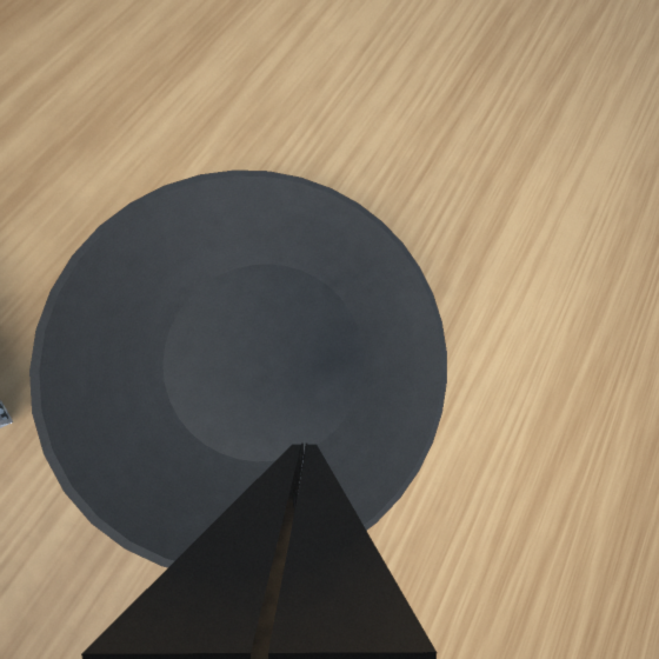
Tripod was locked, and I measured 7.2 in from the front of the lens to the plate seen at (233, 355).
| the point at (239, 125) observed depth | 8 in |
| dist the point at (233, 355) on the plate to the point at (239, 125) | 6.4 in |
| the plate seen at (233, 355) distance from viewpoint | 7.2 in |
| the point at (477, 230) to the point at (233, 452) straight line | 10 in |
